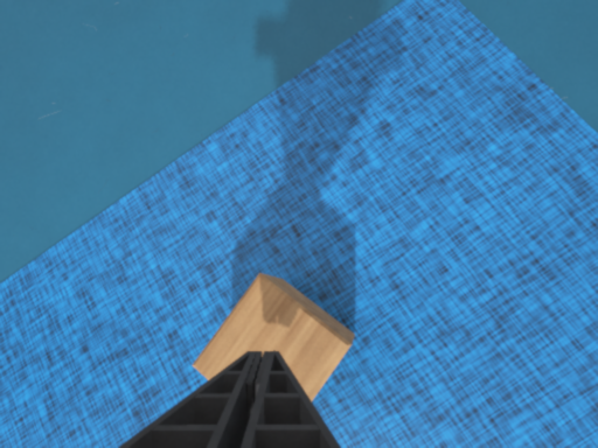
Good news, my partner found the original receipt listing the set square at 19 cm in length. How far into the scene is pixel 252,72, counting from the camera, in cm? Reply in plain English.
The camera is separated from pixel 252,72 by 25.2 centimeters.

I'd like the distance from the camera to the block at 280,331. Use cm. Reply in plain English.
The scene depth at the block at 280,331 is 15.9 centimeters.

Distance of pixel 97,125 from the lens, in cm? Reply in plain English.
The z-distance from the camera to pixel 97,125 is 26.7 centimeters.

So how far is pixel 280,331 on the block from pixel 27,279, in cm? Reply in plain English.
Taking depth into account, pixel 280,331 on the block and pixel 27,279 are 19.9 centimeters apart.

